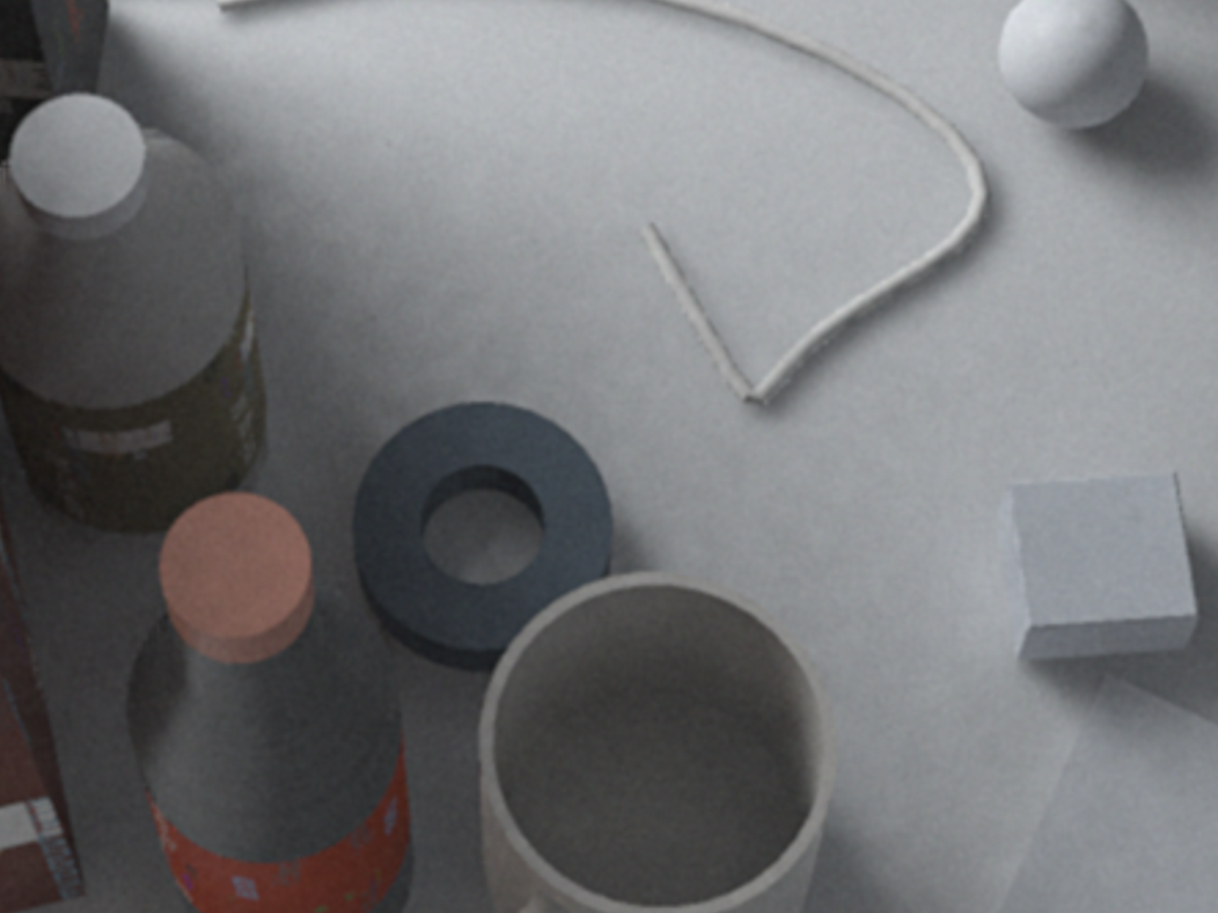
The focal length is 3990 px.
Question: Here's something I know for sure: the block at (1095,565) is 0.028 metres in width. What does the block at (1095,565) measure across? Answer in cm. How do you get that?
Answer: Real size: about 2.8 cm (given)
Answer: 2.8 cm
